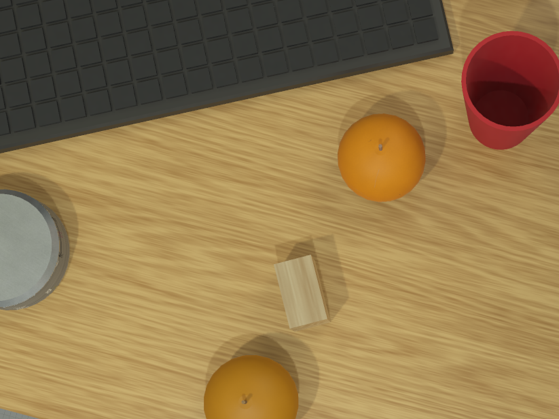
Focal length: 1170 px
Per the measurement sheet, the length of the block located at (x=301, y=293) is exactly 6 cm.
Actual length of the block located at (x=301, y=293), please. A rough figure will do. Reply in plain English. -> Along its longest axis, the block located at (x=301, y=293) measures 6 cm.
